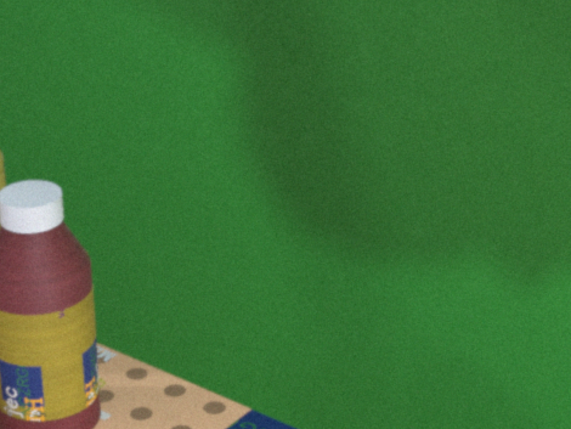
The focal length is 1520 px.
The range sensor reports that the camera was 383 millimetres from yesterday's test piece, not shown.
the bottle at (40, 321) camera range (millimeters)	713
